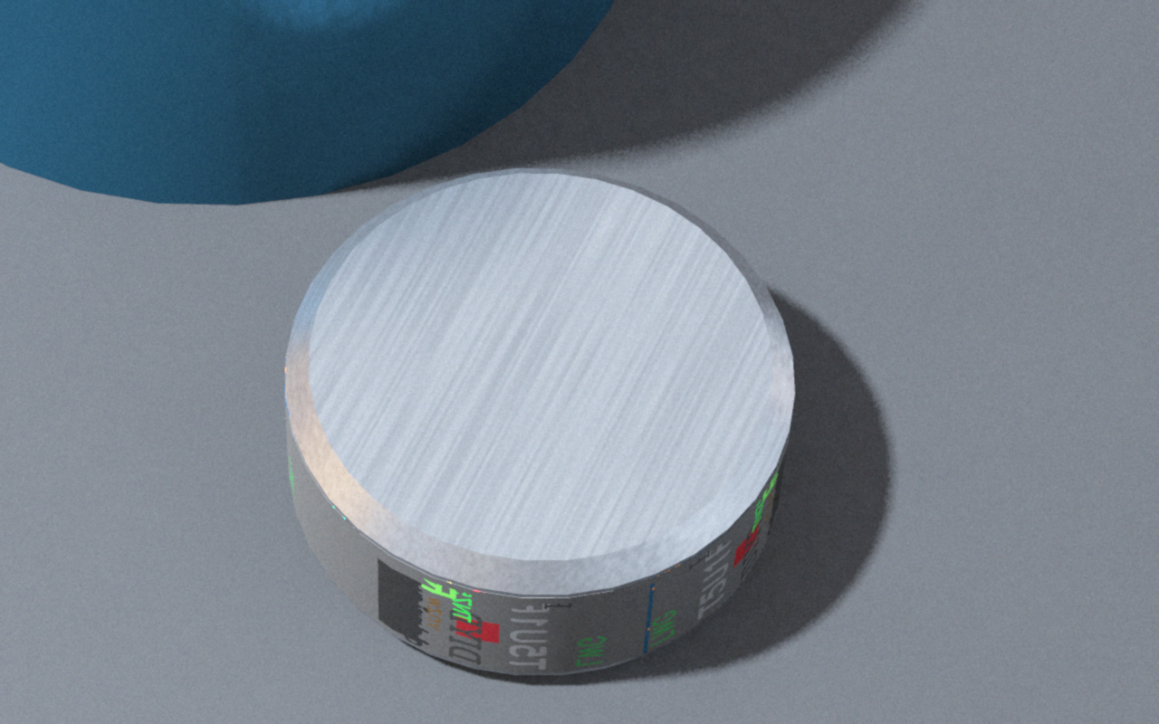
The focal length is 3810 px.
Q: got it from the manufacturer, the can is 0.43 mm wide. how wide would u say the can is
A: 0.43 mm can't be right. It looks like about 83 mm.
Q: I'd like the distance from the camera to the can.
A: 625 mm.
